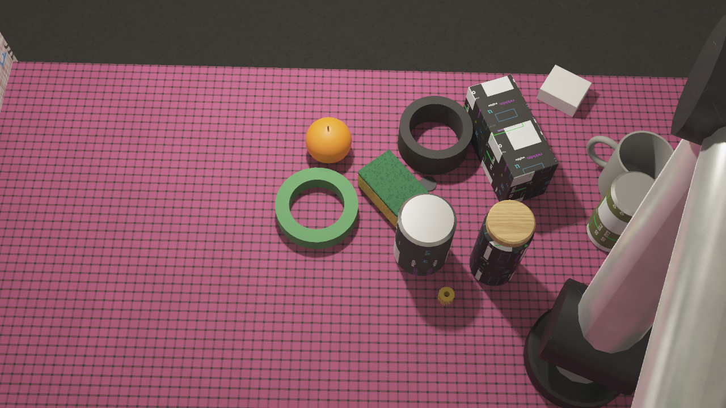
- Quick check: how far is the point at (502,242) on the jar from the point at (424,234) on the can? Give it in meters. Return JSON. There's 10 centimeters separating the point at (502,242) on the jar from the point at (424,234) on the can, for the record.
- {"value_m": 0.1}
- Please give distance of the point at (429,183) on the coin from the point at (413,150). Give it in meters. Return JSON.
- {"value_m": 0.061}
